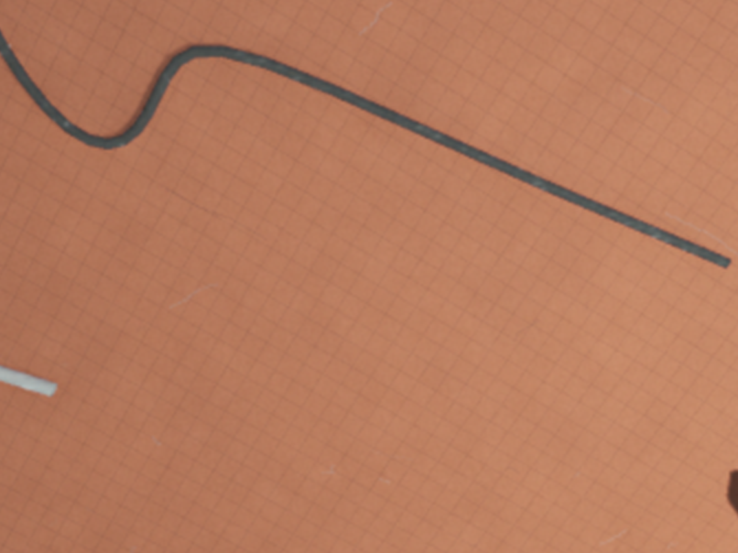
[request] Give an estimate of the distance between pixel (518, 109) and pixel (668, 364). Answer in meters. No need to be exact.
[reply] 0.15
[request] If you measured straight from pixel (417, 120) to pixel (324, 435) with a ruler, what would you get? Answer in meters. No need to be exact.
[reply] 0.16
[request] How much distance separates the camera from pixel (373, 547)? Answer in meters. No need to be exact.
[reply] 0.43
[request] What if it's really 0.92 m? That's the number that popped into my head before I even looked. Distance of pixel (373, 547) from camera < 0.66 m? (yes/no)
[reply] Yes
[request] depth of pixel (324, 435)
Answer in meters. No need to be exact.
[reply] 0.42
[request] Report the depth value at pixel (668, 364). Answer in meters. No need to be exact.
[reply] 0.41
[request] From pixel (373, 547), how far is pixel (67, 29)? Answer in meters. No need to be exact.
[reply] 0.29
